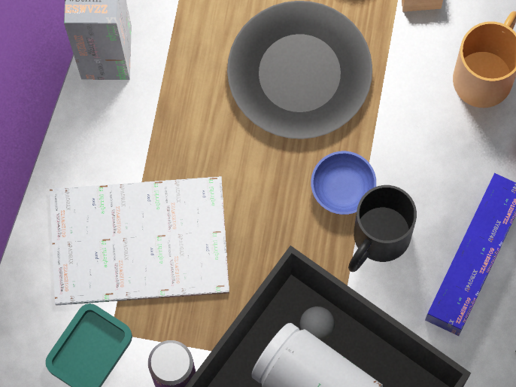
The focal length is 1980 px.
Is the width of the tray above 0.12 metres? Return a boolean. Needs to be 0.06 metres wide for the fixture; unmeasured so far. False
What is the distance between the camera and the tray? 2.44 metres
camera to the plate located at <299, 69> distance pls 2.52 metres
